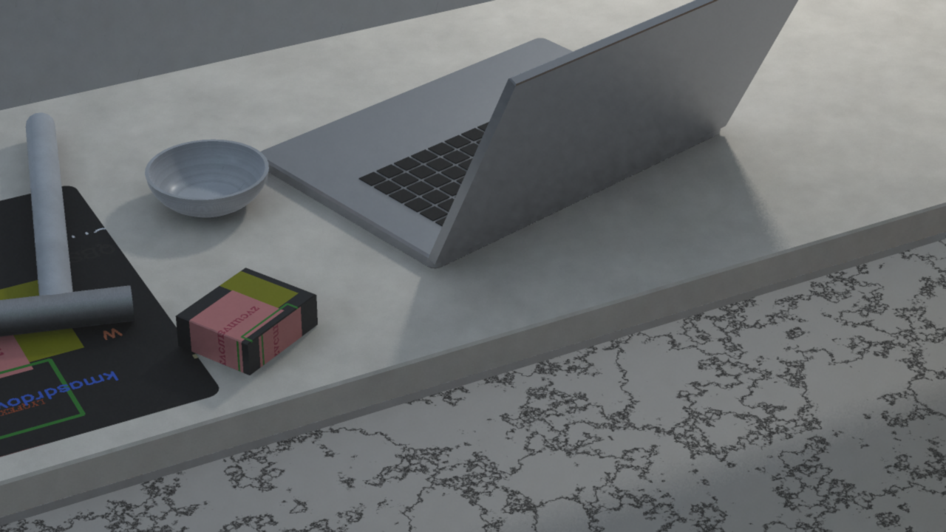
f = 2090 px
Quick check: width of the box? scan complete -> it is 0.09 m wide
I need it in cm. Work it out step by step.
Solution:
True size = 9.0 cm (from the question)
There's nothing to calculate: the width is 9.0 cm.
